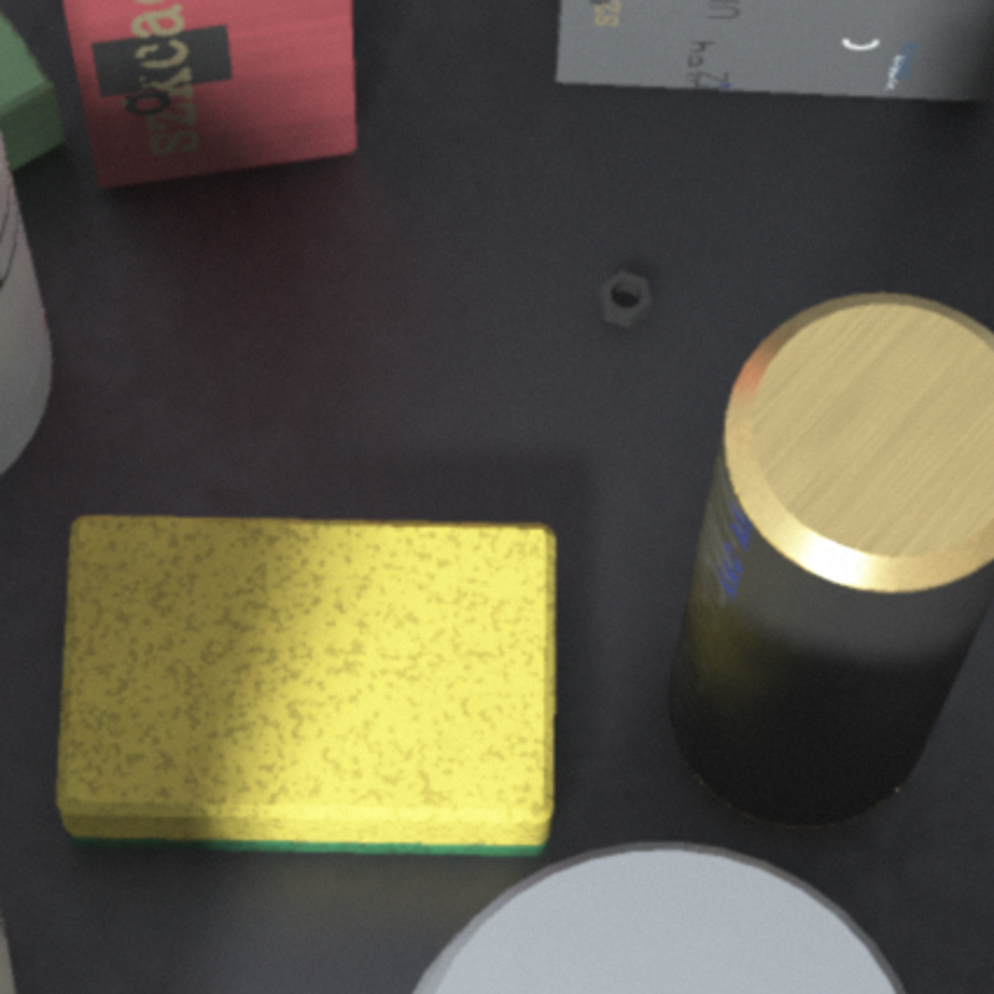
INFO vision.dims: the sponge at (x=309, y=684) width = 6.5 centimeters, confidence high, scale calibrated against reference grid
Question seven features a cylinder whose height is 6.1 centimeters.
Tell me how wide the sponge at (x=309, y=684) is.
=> 6.5 centimeters.
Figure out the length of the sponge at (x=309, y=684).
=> 9.5 centimeters.
